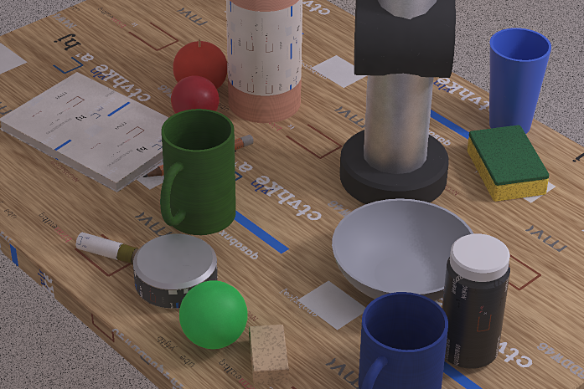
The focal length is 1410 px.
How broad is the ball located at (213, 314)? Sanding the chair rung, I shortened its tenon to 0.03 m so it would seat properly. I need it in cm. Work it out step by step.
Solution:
Depth ≈ 135.8 cm
Opposite edges: (179, 314), (246, 314)
Apparent size = 246 - 179 = 67 px
Real size = depth × apparent size / focal length = 135.8 × 67 / 1410 = 6.5 cm
